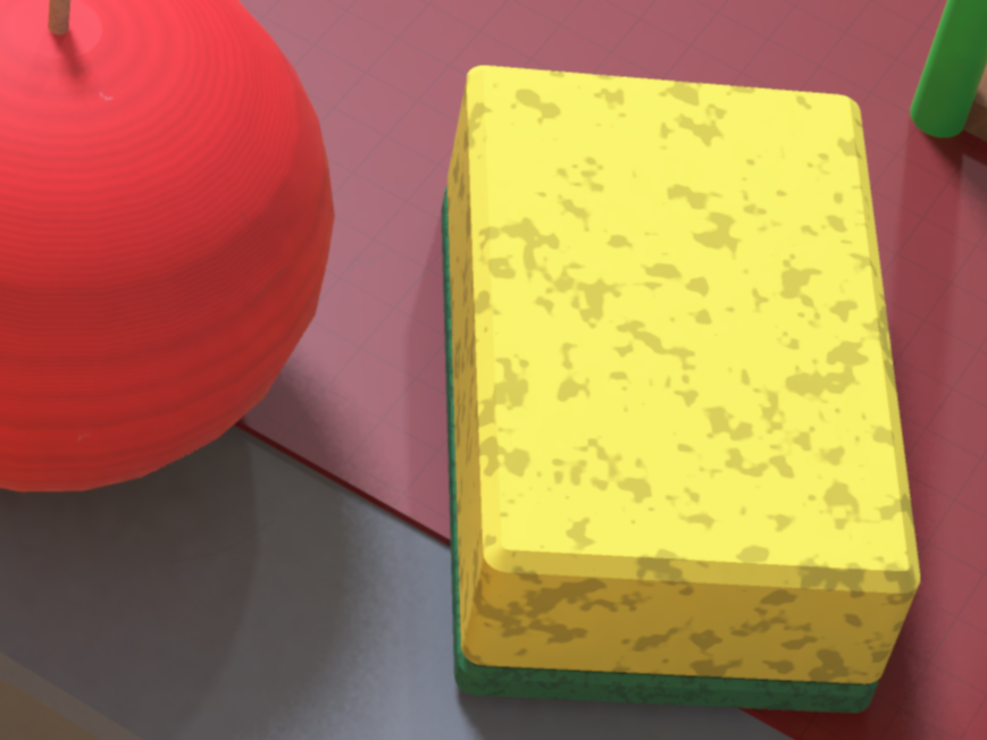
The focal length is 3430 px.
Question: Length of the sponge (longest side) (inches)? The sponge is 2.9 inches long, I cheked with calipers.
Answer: 2.9 inches

